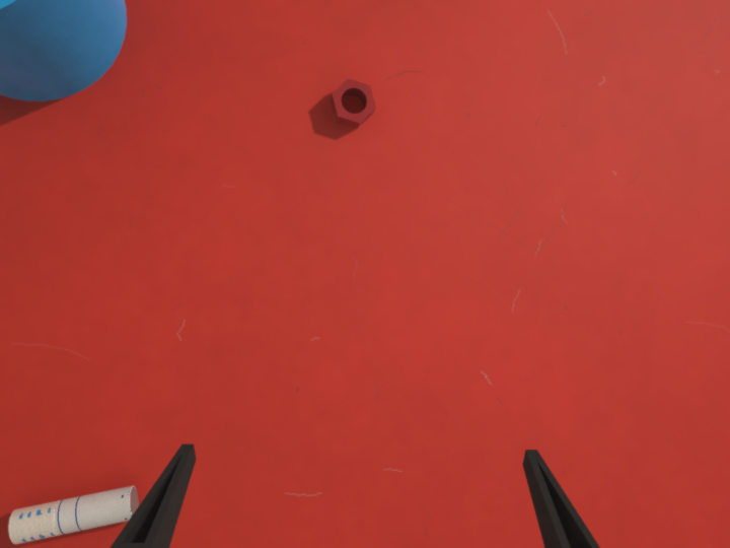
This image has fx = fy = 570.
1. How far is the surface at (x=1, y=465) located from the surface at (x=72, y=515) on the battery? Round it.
4cm
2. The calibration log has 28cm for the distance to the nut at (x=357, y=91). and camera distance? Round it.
28cm
